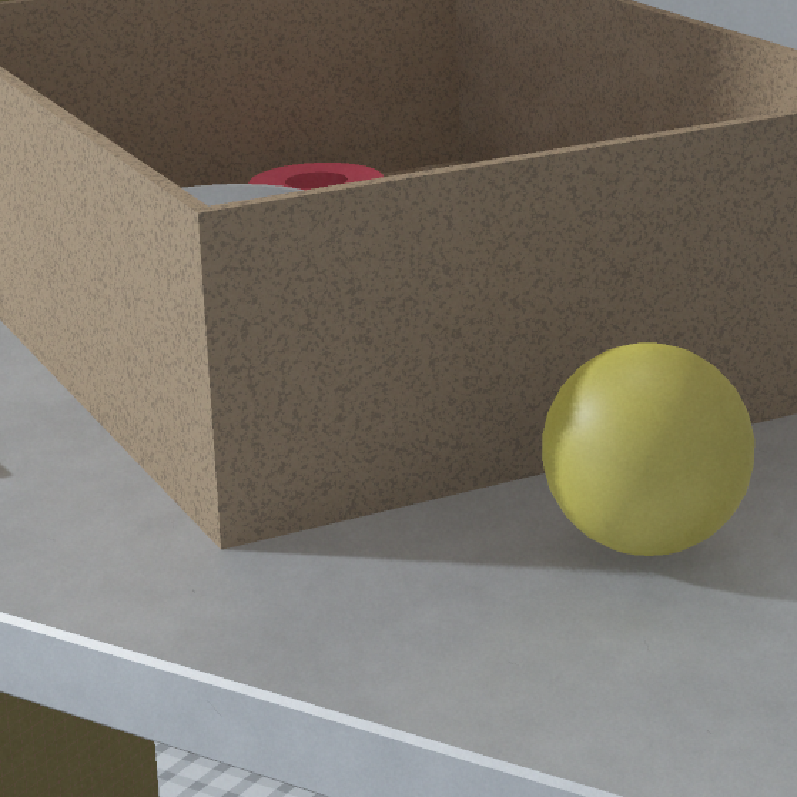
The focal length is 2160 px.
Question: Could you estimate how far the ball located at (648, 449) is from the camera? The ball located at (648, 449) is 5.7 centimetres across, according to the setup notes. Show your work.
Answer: True span ≈ 5.7 cm (as stated)
Edge pixels: (573, 374), (723, 524)
Apparent span = √((723 - 573)² + (524 - 374)²) = 212 px
Depth = focal length × true span / apparent span = 2160 × 5.7 / 212 = 58.1 cm
